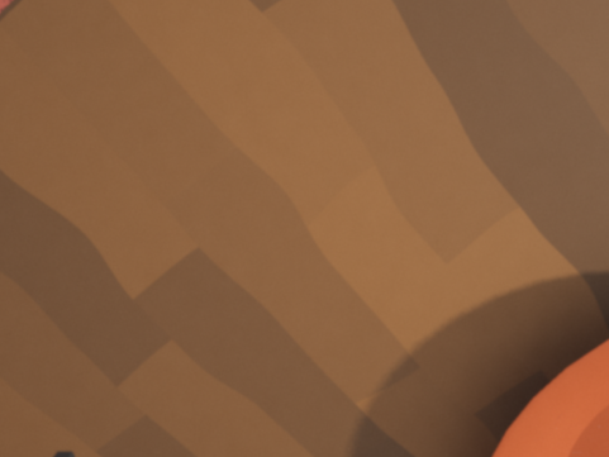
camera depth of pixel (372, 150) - 21.3 cm
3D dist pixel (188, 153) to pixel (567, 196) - 12.7 cm
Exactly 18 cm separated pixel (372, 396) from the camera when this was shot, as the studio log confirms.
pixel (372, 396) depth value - 18 cm
